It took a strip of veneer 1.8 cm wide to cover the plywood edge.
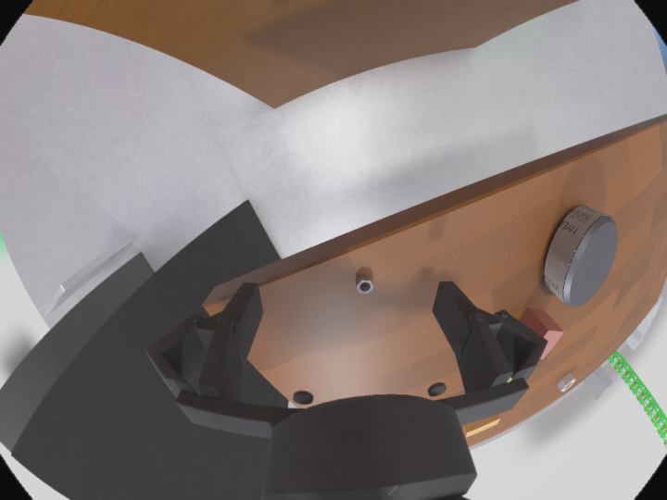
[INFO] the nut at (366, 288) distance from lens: 15 cm
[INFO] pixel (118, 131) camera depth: 80 cm
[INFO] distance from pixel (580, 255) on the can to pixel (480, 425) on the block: 30 cm
